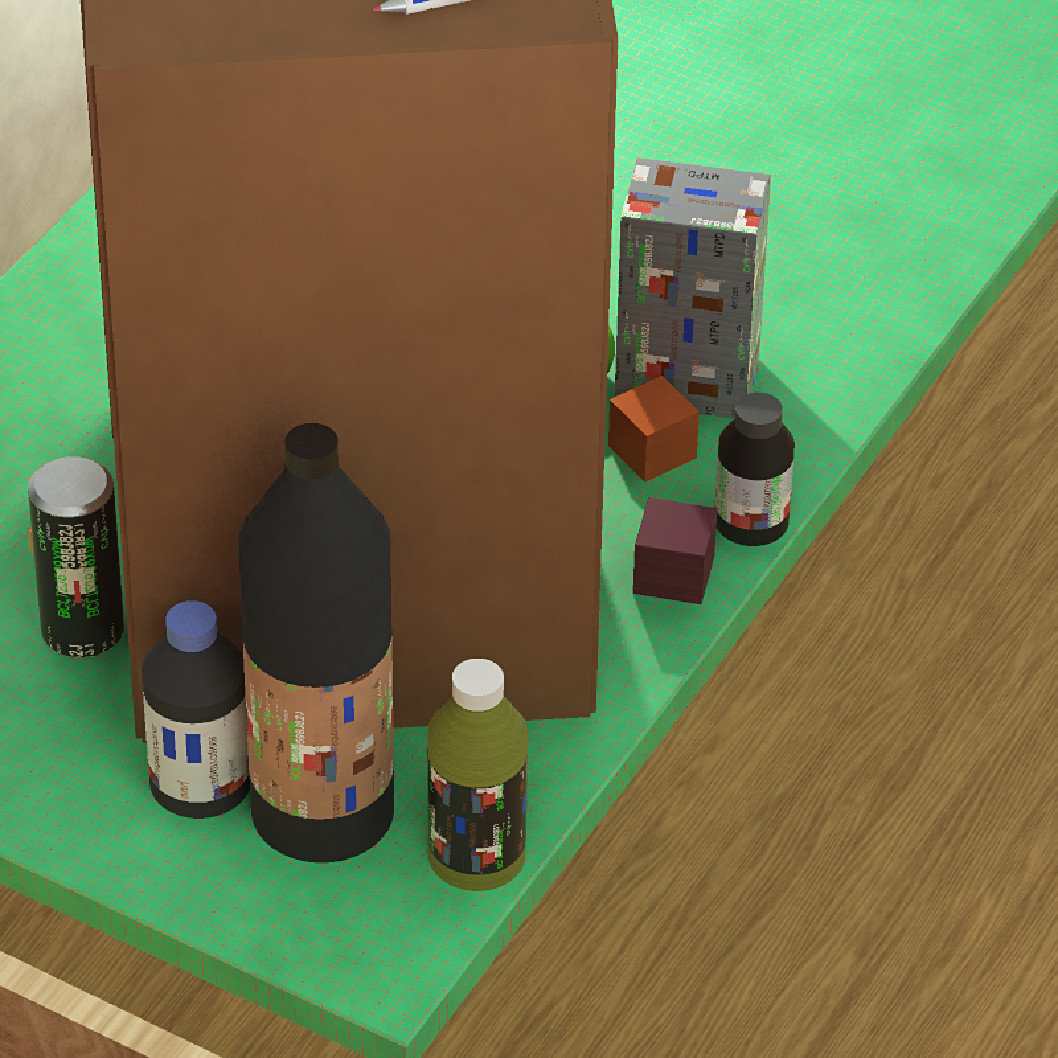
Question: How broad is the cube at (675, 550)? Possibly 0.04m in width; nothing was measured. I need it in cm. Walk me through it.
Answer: Distance: about 282.8 cm
Edges: (635, 544), (713, 557)
Apparent span = sqrt((713 - 635)^2 + (557 - 544)^2) = 79 px
Focal length: about 4470 px
True span = distance * apparent span / focal length = 282.8 * 79 / 4470 = 5.0 cm
